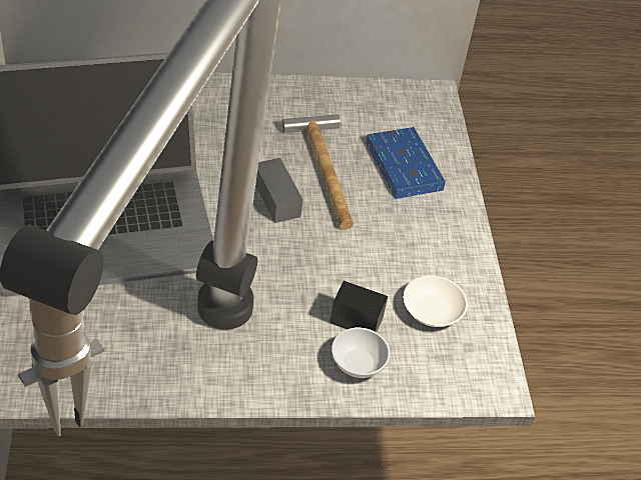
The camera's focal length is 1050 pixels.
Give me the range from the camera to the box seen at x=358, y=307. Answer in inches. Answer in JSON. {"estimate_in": 66.1}
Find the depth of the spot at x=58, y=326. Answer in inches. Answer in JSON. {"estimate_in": 41.7}
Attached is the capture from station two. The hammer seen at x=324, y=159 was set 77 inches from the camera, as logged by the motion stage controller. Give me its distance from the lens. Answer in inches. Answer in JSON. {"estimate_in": 77}
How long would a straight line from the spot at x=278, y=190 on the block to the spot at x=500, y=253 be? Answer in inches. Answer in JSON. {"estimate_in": 40.2}
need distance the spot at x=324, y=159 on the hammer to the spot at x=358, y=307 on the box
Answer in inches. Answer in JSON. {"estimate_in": 15}
